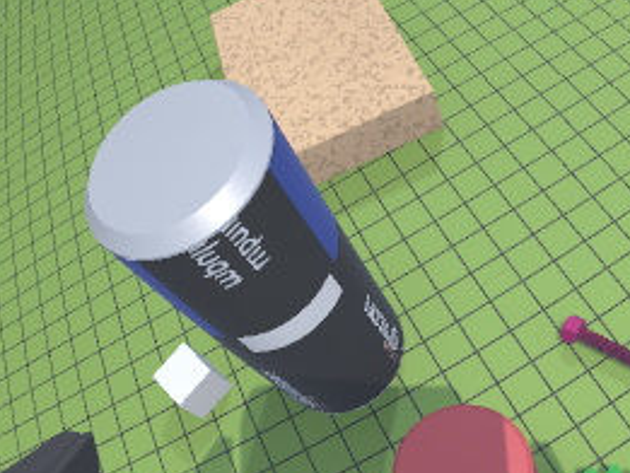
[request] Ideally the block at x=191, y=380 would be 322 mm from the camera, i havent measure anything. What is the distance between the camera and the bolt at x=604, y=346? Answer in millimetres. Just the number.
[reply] 220
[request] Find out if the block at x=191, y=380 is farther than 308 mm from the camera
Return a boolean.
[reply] False
